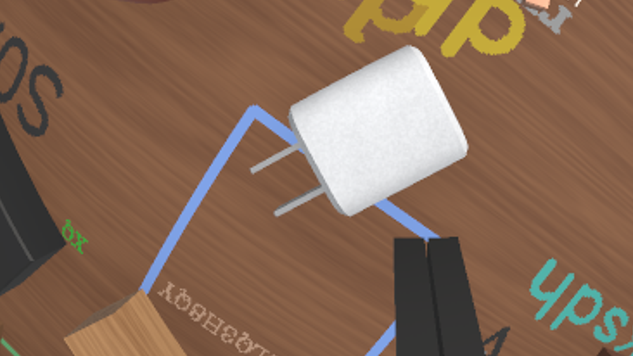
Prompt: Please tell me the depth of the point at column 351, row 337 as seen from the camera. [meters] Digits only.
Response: 0.136

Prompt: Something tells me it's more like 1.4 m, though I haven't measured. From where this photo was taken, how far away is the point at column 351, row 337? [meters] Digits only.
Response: 0.136

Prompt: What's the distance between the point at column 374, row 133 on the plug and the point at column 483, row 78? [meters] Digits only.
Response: 0.038

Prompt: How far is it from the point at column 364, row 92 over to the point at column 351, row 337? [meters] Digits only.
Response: 0.076

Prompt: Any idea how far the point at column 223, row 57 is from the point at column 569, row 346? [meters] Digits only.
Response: 0.141

